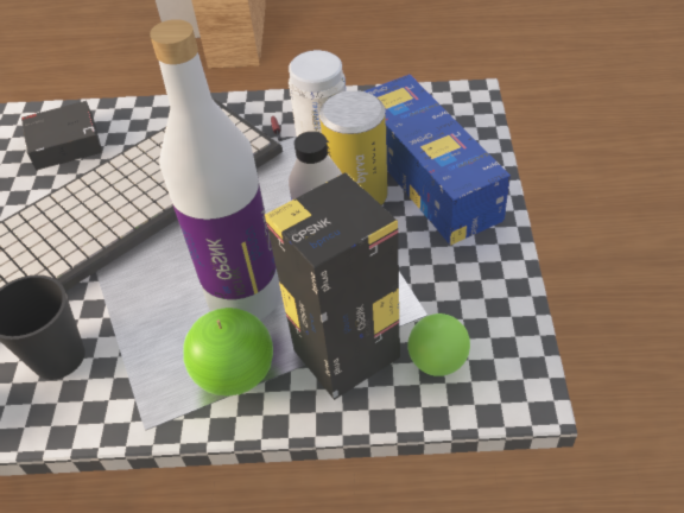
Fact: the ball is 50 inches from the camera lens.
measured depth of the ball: 50 inches
